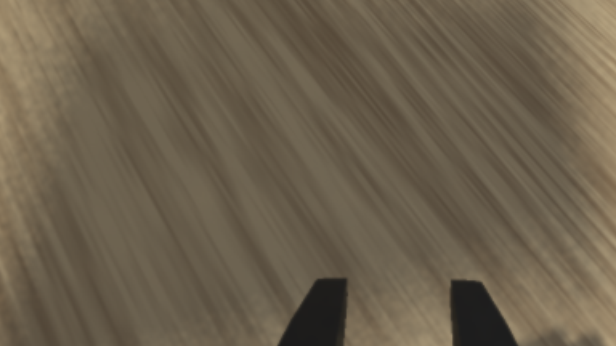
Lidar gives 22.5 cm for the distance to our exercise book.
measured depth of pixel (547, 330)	16.1 cm
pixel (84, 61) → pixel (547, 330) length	14.4 cm
